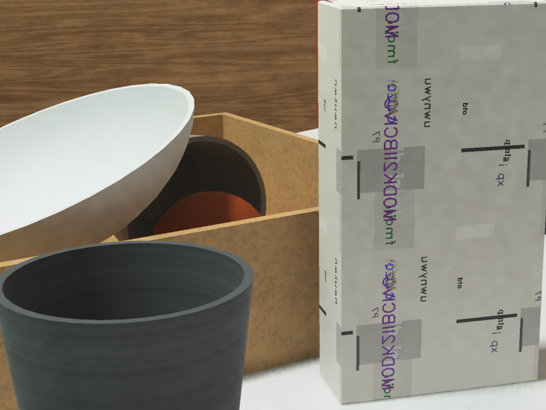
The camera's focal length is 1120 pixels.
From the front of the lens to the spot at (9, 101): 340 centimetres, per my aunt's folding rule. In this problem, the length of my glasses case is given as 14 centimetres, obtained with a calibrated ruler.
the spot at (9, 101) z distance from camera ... 340 centimetres
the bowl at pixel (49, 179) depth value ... 65 centimetres
